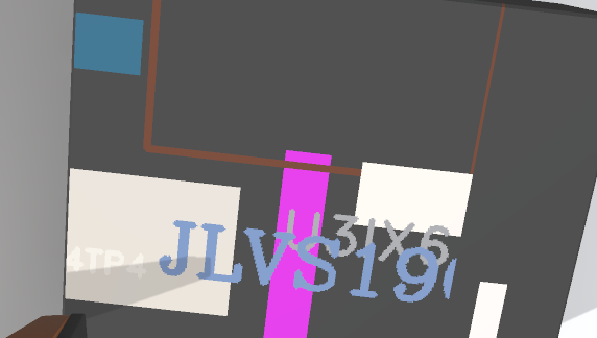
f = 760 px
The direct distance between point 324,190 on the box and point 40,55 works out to 10.4 cm.
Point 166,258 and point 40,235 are 7.5 cm apart.
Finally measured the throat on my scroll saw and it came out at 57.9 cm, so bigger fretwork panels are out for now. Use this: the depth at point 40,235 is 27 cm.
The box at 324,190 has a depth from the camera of 20.6 cm.
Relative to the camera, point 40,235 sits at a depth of 27 cm.
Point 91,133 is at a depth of 20.1 cm.
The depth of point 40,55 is 25.2 cm.
